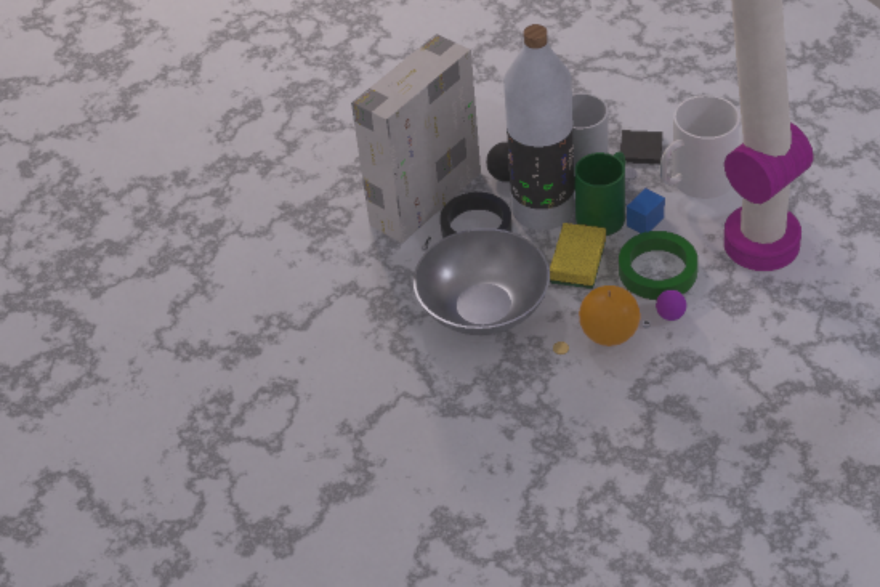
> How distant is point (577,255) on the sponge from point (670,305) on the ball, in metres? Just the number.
0.15
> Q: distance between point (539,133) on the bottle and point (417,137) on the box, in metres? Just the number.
0.16
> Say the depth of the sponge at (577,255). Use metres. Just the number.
2.2
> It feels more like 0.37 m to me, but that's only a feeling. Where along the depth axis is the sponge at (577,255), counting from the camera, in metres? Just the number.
2.2
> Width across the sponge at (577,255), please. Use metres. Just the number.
0.06
